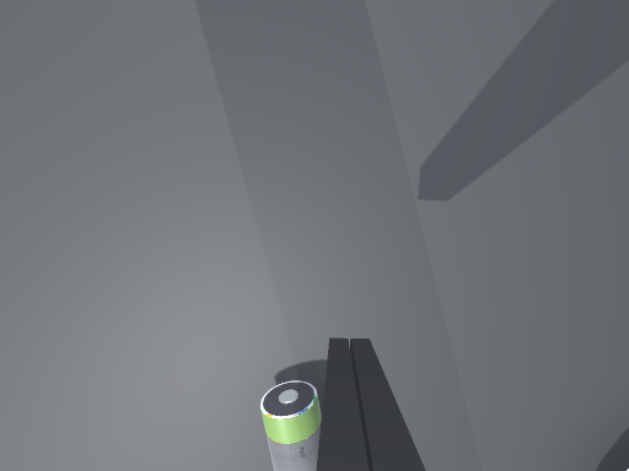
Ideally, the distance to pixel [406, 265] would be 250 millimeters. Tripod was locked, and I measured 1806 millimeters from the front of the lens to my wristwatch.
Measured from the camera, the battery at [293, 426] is 188 millimeters away.
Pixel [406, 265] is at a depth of 200 millimeters.
